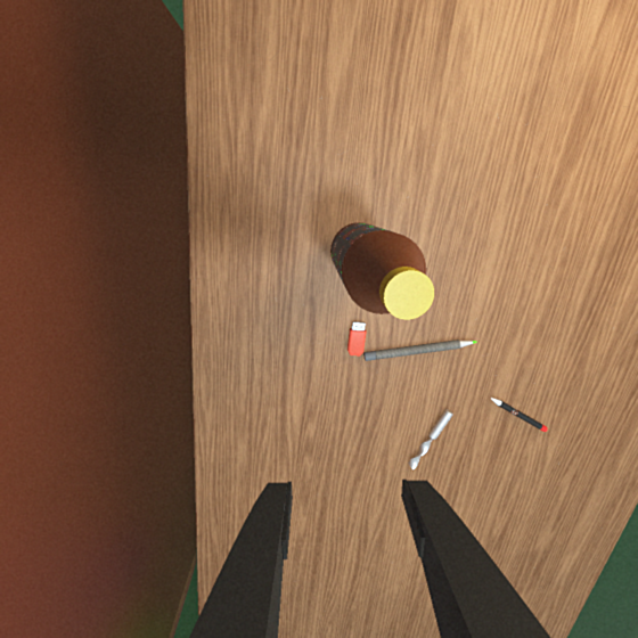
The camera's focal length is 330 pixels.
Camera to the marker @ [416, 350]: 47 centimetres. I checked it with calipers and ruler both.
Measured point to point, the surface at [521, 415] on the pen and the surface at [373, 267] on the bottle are 42 centimetres apart.
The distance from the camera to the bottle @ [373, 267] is 25 centimetres.
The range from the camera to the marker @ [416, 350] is 47 centimetres.
